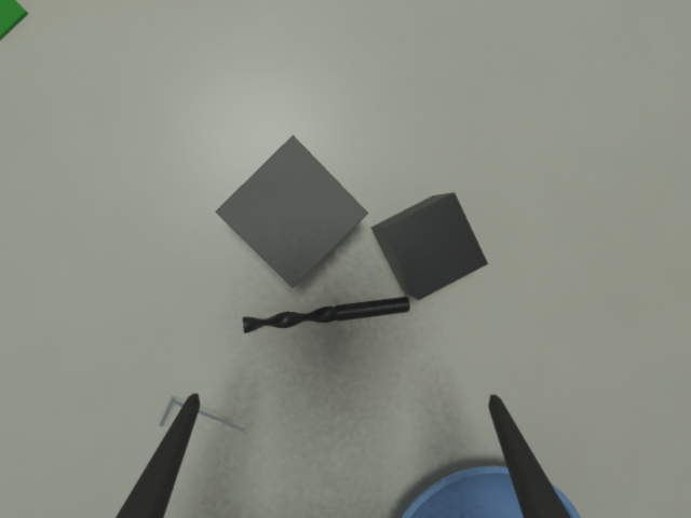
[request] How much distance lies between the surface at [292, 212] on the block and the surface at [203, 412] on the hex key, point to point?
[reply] 115 mm
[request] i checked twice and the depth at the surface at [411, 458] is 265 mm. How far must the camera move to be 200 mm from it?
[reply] 65 mm
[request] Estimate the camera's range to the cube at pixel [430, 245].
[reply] 221 mm
